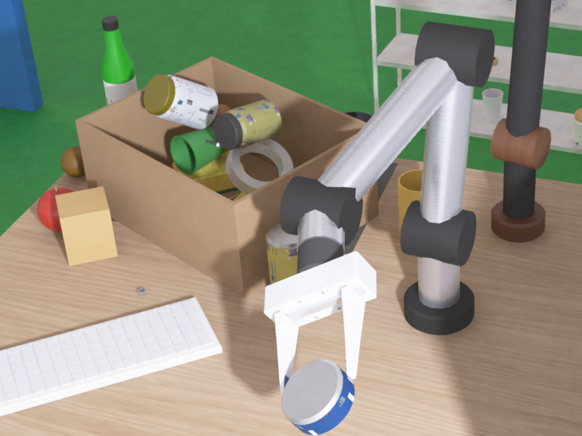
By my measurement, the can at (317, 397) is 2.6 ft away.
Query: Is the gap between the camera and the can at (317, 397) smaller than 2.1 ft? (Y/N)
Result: N.
